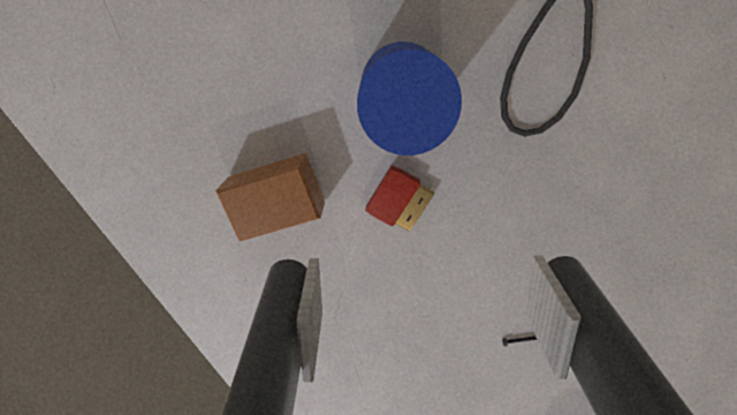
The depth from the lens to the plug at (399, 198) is 26 centimetres.
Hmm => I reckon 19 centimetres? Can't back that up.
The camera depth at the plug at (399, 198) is 26 centimetres.
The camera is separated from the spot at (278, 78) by 24 centimetres.
